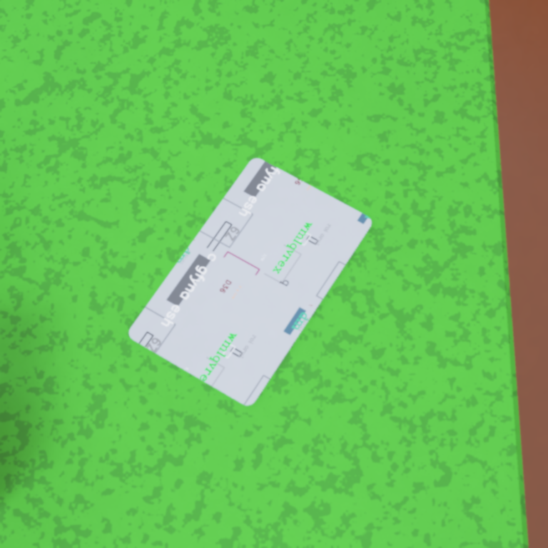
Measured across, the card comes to 0.05 metres.
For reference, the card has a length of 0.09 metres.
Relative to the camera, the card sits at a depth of 0.49 metres.
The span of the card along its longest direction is 0.09 metres.
